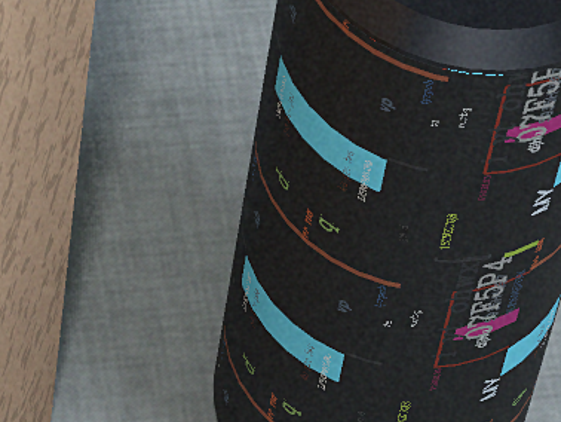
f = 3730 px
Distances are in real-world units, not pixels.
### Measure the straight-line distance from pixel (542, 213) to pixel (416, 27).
Roughly 4.8 centimeters.

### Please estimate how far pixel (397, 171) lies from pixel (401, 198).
My estimate is 0.6 centimeters.

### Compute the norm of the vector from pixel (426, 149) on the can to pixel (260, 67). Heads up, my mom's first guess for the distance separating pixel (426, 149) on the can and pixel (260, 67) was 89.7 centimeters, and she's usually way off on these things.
Around 14.9 centimeters, point to point.

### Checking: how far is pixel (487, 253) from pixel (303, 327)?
Close to 3.9 centimeters.

